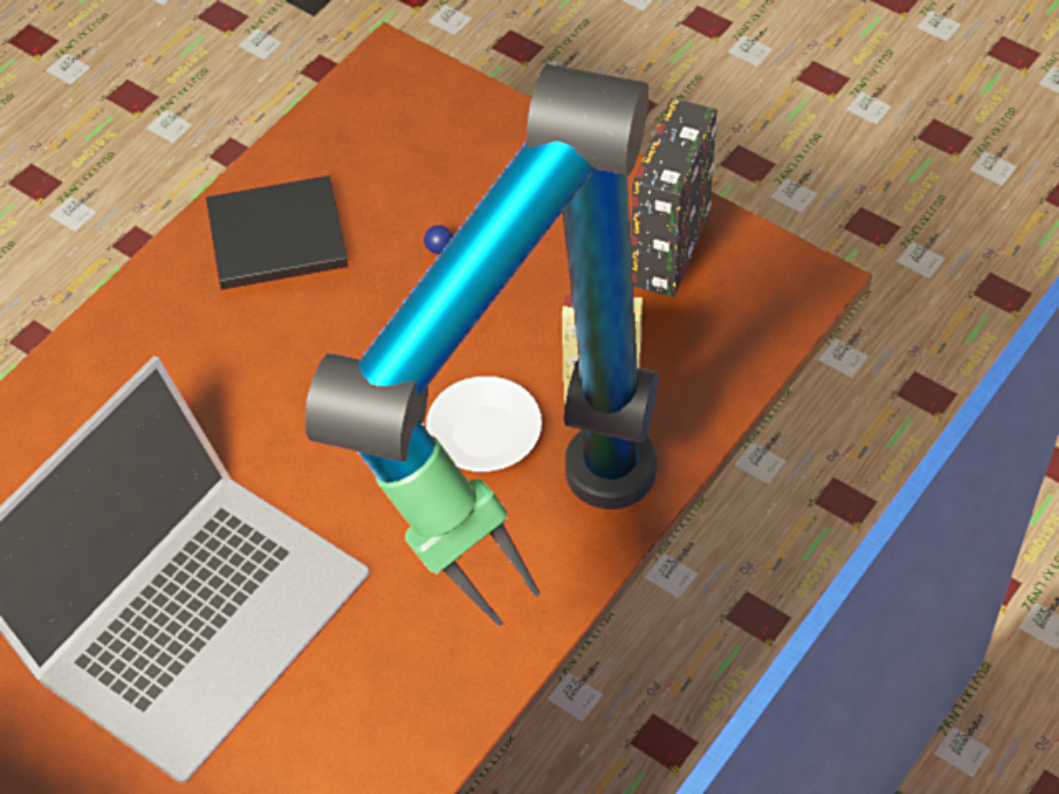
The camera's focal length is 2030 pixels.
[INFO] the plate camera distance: 2.57 meters
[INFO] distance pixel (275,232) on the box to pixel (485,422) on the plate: 0.42 meters
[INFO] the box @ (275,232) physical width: 0.17 meters
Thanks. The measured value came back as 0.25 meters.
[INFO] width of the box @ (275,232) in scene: 0.25 meters
